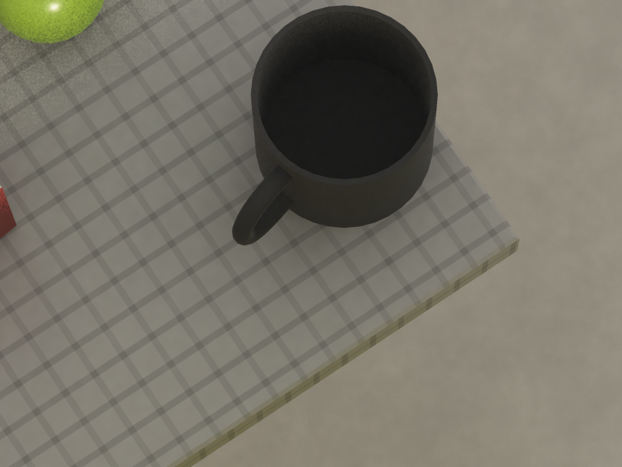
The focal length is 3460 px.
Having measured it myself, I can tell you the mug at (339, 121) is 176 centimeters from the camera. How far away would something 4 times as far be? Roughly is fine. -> 704 centimeters
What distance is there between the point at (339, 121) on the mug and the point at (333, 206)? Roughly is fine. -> 7 centimeters
